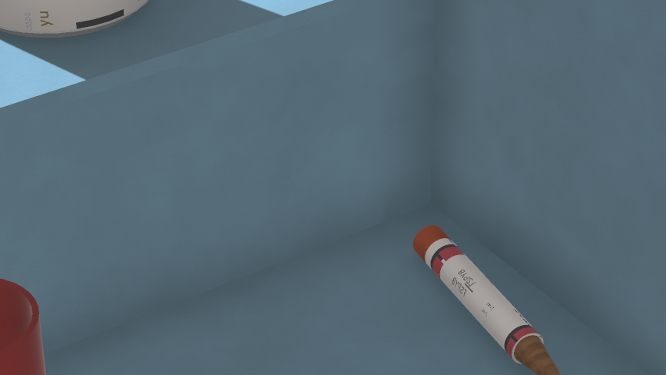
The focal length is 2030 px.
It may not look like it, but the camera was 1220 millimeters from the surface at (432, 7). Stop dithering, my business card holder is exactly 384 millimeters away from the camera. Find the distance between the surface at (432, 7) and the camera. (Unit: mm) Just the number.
1220

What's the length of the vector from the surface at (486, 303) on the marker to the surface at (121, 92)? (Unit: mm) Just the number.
245

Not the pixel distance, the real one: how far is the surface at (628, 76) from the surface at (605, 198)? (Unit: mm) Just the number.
85

